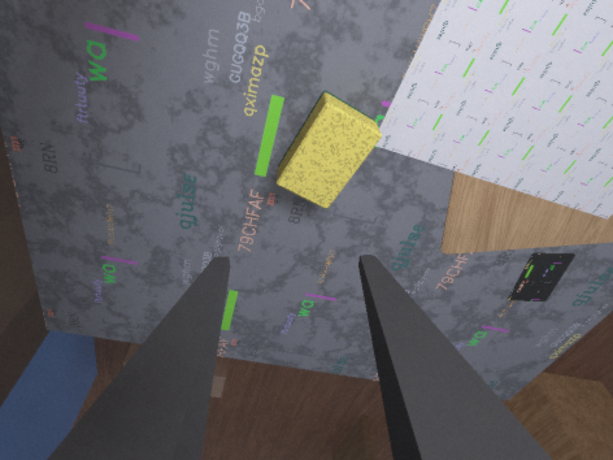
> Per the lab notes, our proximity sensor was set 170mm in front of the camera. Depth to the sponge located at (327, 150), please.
339mm
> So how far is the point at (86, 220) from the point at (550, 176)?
521mm
